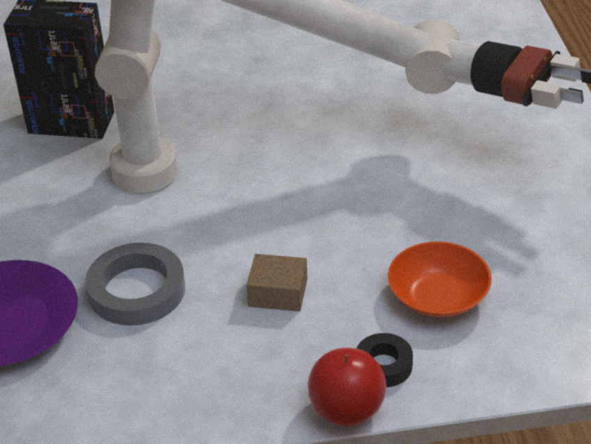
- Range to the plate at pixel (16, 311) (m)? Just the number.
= 1.44
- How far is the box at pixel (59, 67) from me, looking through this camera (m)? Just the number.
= 1.62
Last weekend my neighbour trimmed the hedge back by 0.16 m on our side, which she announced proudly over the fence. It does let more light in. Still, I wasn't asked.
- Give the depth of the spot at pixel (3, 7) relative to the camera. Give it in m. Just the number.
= 1.95
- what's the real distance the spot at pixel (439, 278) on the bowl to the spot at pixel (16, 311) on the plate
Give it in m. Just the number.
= 0.49
